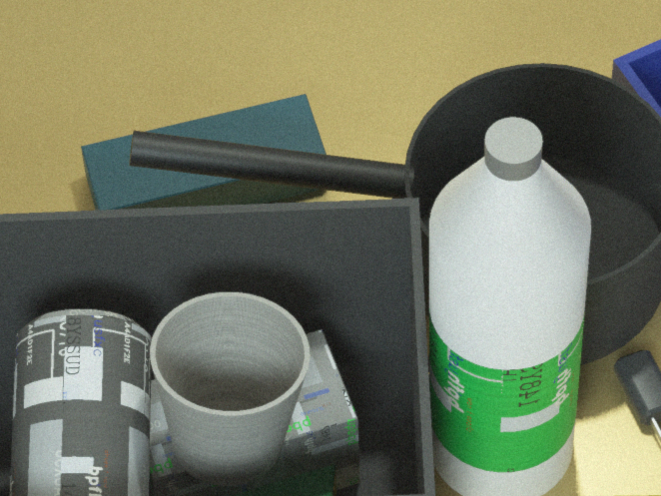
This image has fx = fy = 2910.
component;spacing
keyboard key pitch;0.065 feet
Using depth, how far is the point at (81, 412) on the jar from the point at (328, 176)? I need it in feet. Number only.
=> 0.8
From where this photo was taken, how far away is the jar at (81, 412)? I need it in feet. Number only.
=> 5.3
